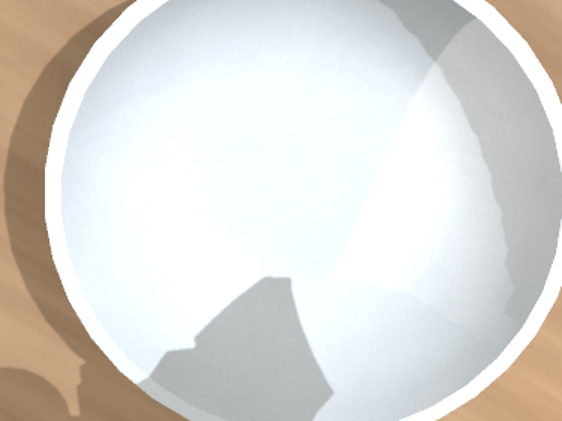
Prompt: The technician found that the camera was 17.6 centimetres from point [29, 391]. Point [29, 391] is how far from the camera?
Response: The camera is 17.6 centimetres from point [29, 391].

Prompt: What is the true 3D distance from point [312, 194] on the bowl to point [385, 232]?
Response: Straight line: 1.4 centimetres.

